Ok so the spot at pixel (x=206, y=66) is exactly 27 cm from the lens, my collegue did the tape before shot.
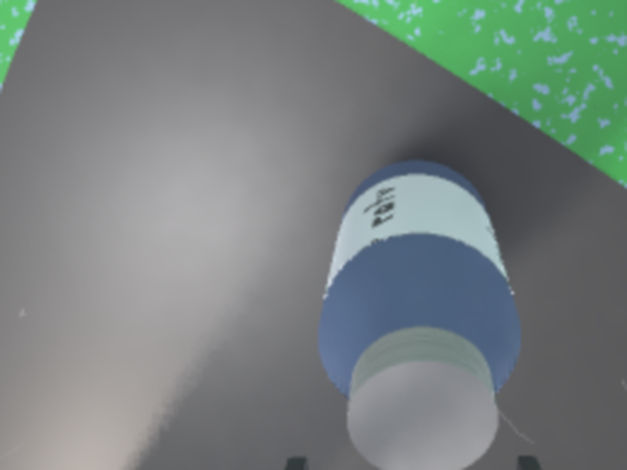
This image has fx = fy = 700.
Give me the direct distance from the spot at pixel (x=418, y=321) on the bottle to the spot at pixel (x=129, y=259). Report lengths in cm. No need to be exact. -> 17
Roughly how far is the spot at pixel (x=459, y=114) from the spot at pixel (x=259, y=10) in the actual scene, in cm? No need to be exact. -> 9
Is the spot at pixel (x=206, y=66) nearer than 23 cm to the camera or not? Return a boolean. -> false
